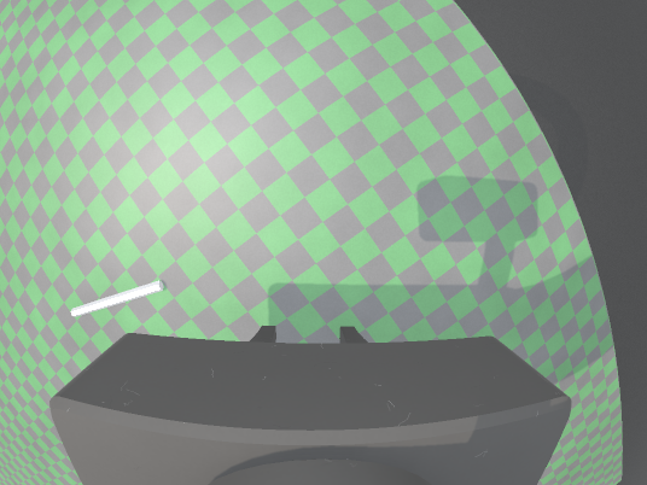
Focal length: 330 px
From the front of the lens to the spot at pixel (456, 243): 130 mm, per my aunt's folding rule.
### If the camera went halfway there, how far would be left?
65 mm

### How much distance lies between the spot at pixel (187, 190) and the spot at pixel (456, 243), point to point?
About 112 mm

